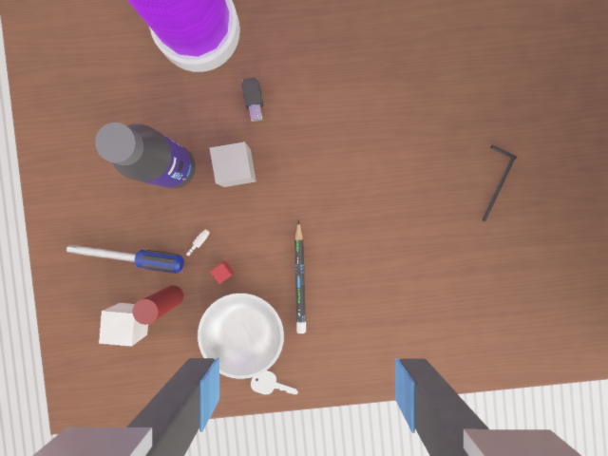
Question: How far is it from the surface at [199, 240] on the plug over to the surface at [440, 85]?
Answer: 31 centimetres

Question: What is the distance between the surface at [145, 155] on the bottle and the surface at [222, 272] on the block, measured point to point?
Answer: 13.8 centimetres

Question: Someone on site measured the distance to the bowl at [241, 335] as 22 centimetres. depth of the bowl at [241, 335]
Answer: 22 centimetres

